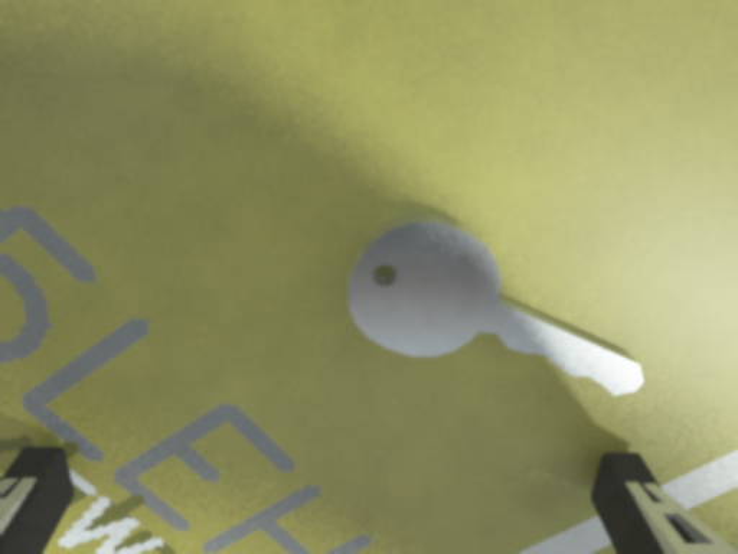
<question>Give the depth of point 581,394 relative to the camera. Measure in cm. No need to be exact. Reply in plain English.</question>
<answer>The camera is 11 cm from point 581,394.</answer>
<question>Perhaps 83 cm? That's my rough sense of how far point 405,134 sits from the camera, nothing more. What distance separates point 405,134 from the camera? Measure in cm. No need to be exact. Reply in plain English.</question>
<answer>It's roughly 9 cm from the lens.</answer>
